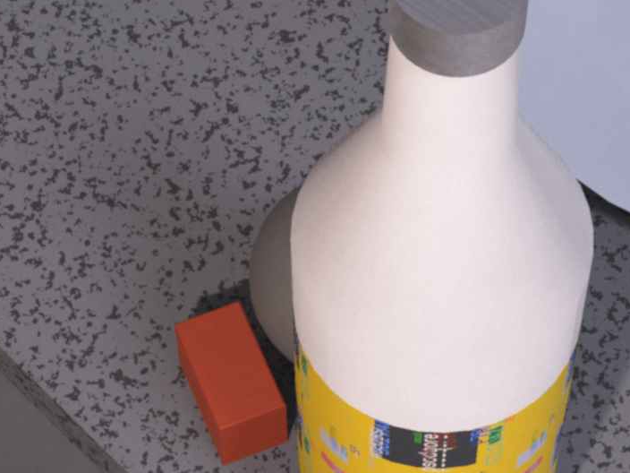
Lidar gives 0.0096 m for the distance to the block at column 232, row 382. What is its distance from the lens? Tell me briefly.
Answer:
It looks closer to 0.811 m, so I'd double-check that 0.0096 m.
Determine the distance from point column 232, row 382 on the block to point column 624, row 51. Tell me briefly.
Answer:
0.191 m
